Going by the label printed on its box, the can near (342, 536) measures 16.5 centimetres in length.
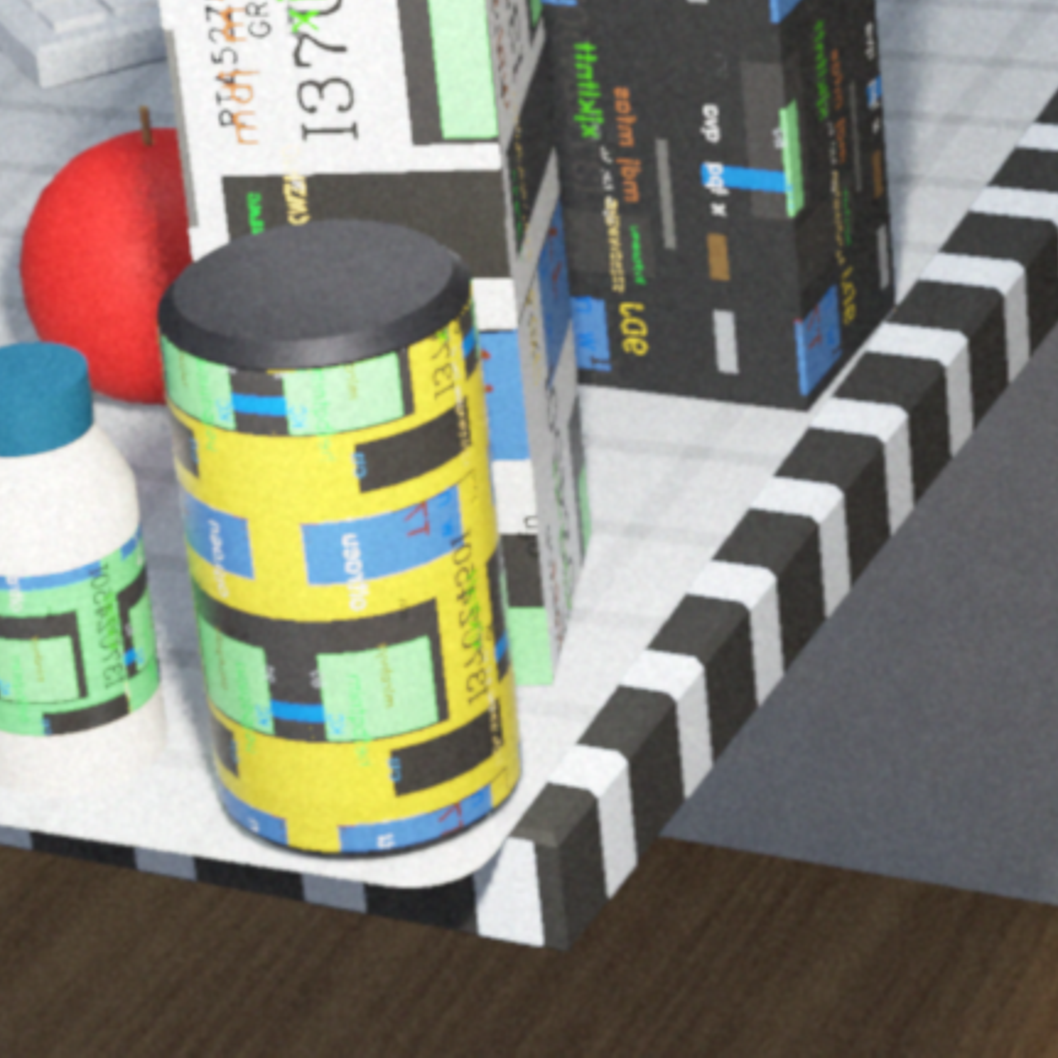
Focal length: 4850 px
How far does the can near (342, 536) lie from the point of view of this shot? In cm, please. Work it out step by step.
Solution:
Real span ~ 16.5 cm (as stated)
Edges: (306, 222), (376, 858)
Span in the image = sqrt((376 - 306)**2 + (858 - 222)**2) = 640 px
Distance = focal length * real span / span in the image = 4850 * 16.5 / 640 = 125.0 cm
